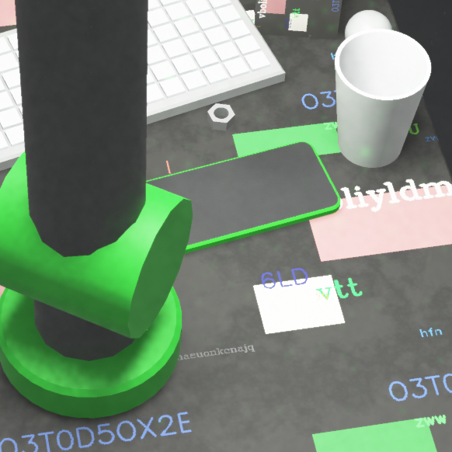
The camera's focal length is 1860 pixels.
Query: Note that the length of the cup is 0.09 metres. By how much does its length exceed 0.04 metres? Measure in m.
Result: 0.05 metres
